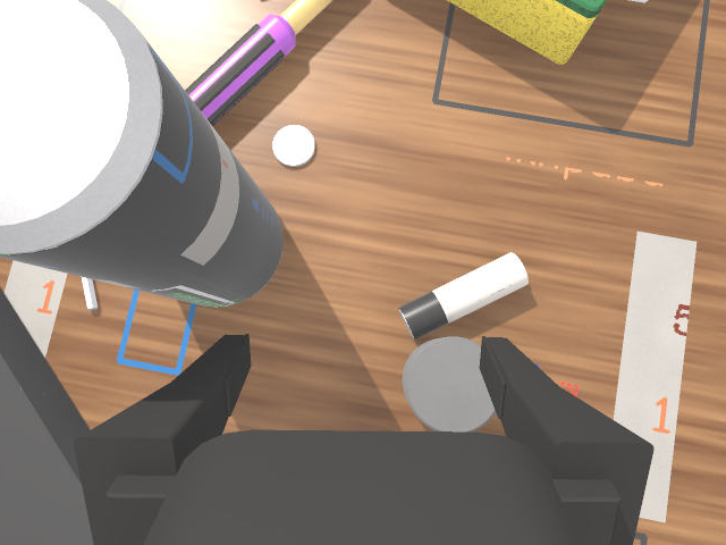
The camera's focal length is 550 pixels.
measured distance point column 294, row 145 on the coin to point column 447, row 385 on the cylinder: 0.117m
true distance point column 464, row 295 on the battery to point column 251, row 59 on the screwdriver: 0.127m
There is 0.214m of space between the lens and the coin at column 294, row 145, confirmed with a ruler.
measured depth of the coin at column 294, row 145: 0.214m
